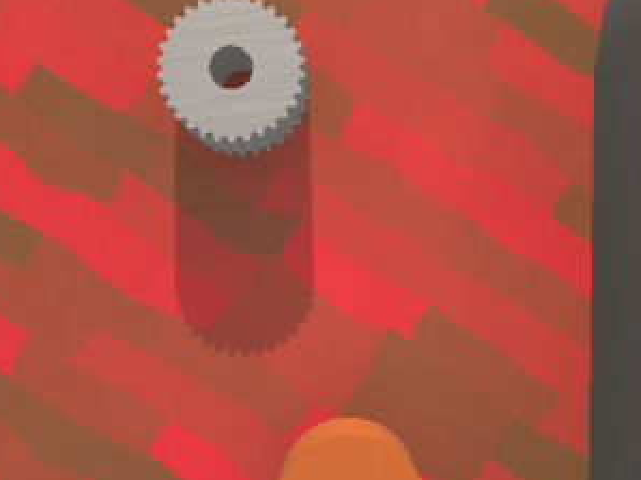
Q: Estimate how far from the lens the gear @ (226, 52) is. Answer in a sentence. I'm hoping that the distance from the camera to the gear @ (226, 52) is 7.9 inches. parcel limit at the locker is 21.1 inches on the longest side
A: The distance between the lens and the gear @ (226, 52) is 7.2 inches.
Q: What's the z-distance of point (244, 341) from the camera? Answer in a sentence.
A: Relative to the camera, point (244, 341) sits at a depth of 7.7 inches.
